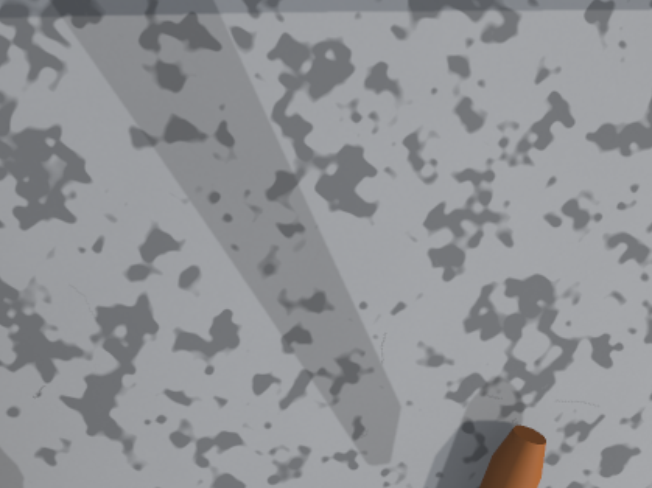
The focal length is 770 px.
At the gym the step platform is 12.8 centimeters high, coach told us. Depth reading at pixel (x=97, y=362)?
~13.2 centimeters

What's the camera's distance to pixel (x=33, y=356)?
~13 centimeters

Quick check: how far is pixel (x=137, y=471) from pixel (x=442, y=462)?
~5.8 centimeters

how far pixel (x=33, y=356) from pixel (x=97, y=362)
~1.1 centimeters

